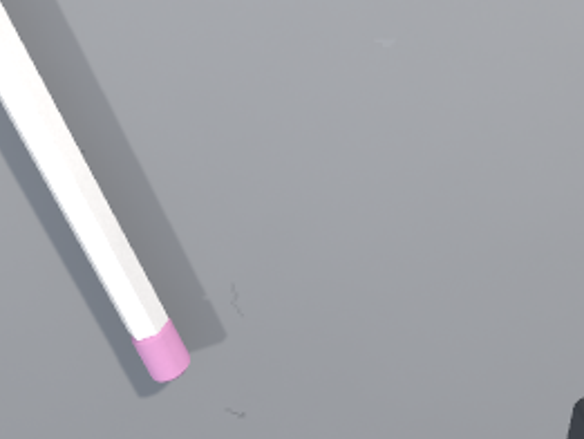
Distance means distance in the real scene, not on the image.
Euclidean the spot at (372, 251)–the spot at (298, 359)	3cm
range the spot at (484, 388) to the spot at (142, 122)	9.4cm
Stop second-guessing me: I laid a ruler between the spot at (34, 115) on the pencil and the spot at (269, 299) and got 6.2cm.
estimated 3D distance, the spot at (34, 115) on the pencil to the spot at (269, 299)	6.2cm
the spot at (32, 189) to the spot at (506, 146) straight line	9.2cm
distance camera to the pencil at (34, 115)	14.6cm
